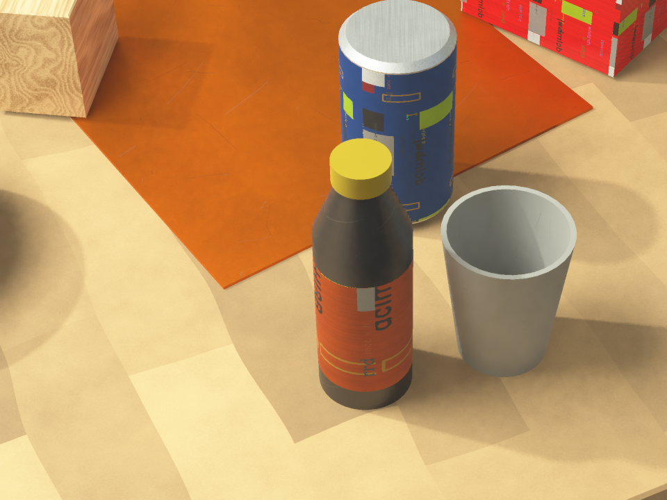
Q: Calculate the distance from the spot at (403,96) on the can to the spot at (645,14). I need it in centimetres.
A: Going straight from the spot at (403,96) on the can to the spot at (645,14) covers 24 cm.
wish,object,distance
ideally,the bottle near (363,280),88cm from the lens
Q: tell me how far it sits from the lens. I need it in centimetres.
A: The camera is separated from the bottle near (363,280) by 84.6 cm.
